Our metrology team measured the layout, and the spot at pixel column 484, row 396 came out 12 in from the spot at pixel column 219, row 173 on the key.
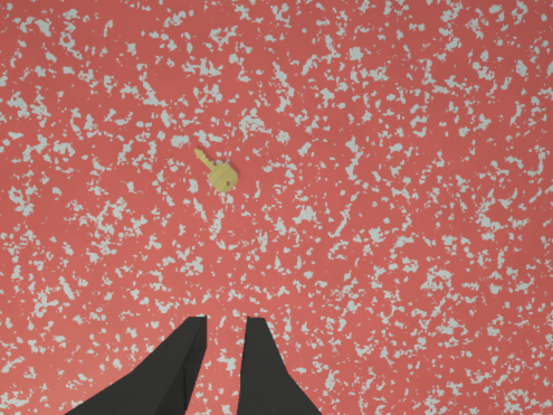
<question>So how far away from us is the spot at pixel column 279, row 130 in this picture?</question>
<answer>12.9 in</answer>
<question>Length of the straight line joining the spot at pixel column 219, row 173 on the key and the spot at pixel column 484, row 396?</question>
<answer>12 in</answer>
